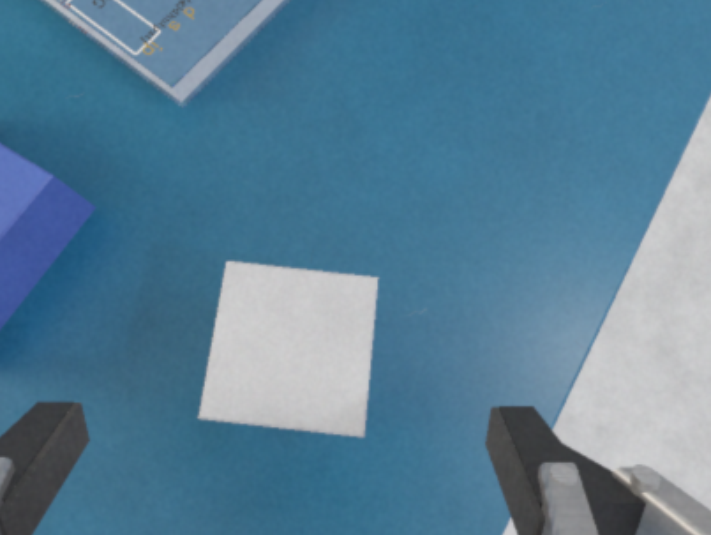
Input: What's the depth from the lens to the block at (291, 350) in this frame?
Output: Somewhere near 135mm.
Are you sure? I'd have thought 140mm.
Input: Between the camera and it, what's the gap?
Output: It's about 135mm away.
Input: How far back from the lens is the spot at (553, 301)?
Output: The camera is 200mm from the spot at (553, 301).
